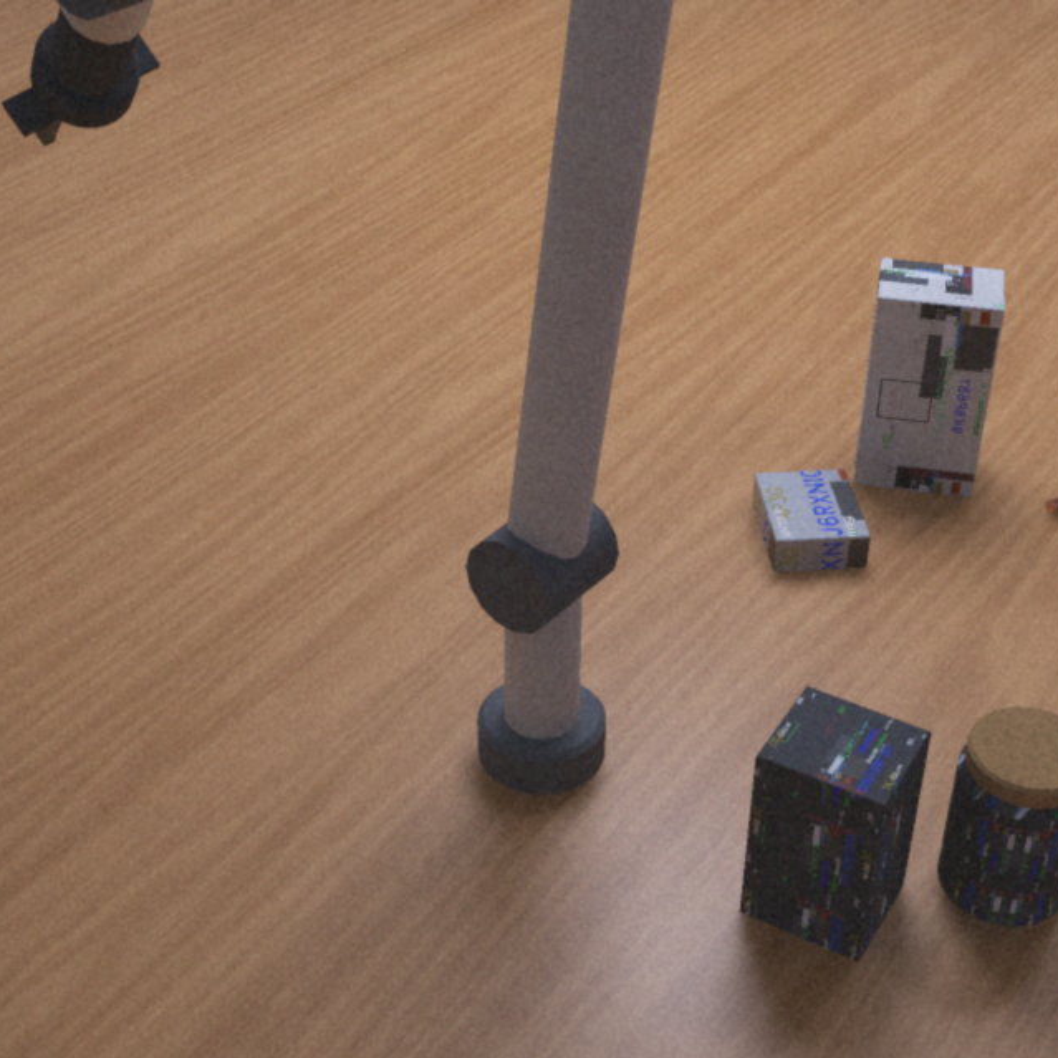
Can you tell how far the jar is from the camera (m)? 1.029
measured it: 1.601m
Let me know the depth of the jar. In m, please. 1.601
